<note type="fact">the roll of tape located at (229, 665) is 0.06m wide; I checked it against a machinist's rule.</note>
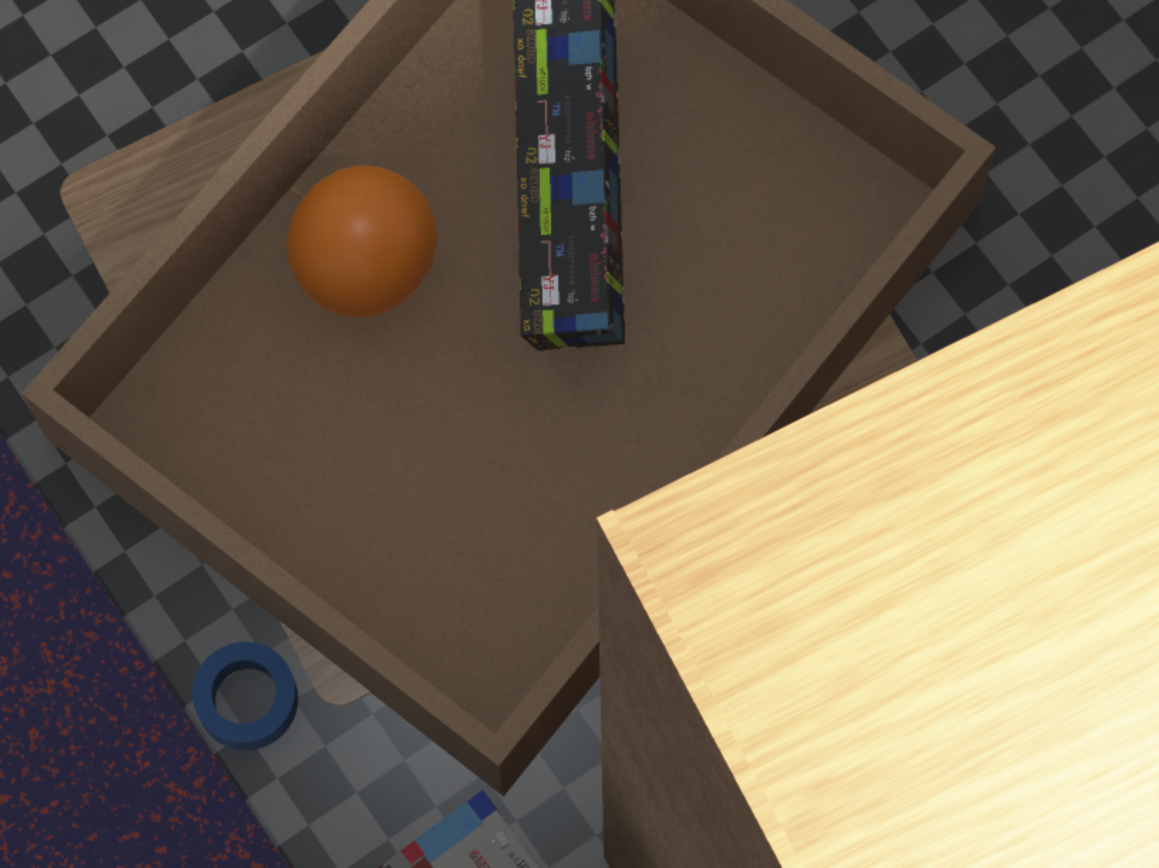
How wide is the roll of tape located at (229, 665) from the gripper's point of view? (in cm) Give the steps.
Physical size = 6.0 cm (as stated)
There's nothing to calculate: the width is 6.0 cm.
